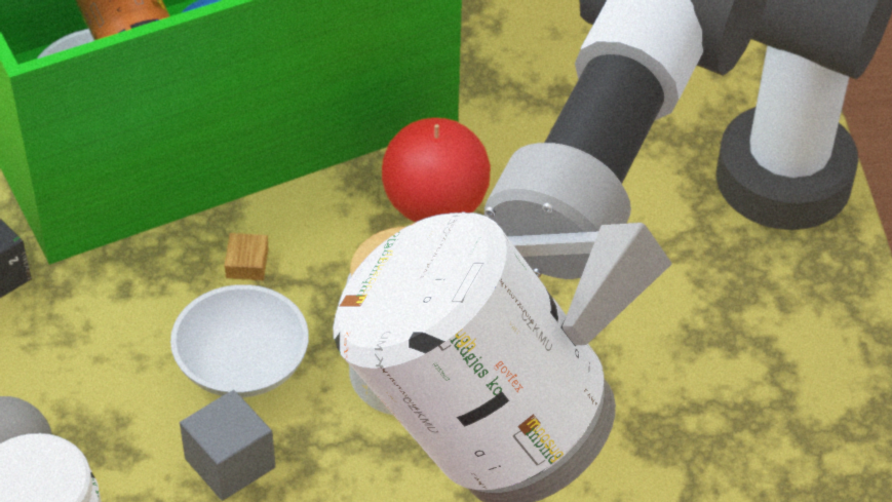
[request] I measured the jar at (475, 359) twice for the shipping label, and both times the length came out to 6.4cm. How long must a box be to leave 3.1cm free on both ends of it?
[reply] 12.6cm
